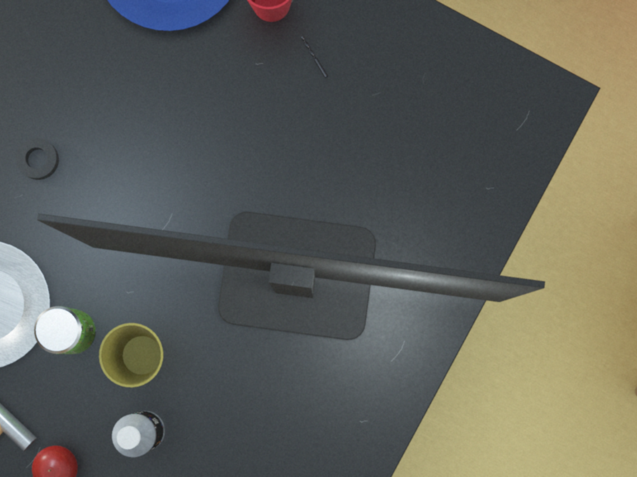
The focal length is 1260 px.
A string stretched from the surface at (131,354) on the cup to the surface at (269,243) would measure 26 centimeters.
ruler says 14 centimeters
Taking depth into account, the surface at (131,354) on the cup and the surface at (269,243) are 14 centimeters apart.
